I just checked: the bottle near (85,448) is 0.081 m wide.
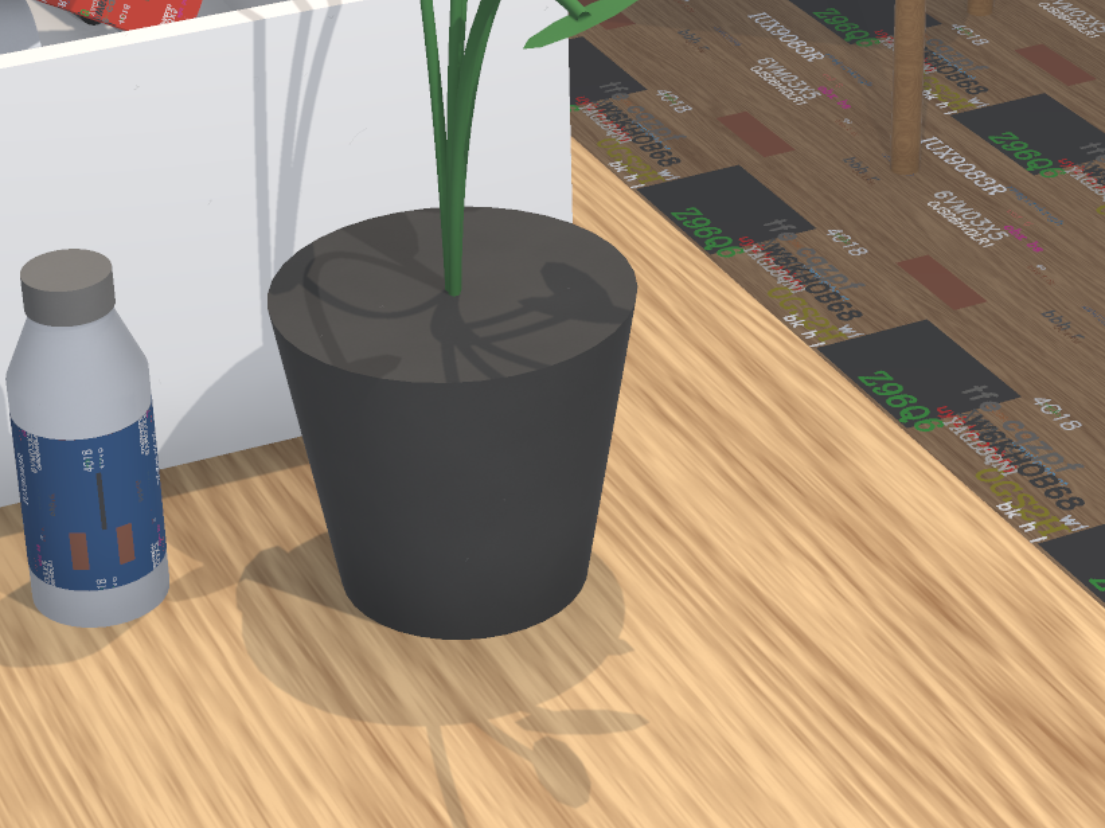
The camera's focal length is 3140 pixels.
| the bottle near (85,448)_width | 0.081 m |
